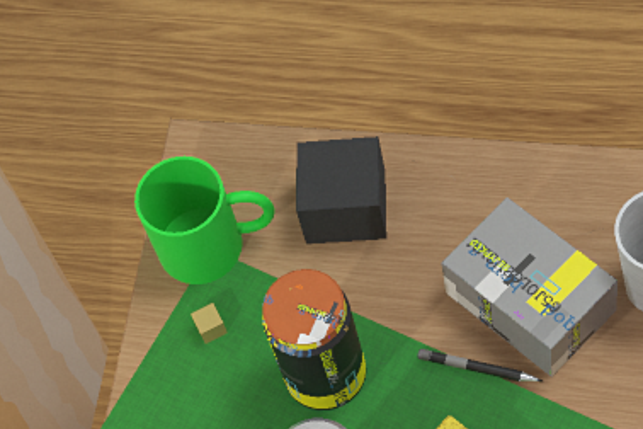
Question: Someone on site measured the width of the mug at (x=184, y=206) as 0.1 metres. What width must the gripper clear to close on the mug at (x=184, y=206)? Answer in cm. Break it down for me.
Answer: Real size = 10.0 cm (from the question)
No estimate is needed, so the answer is 10.0 cm.
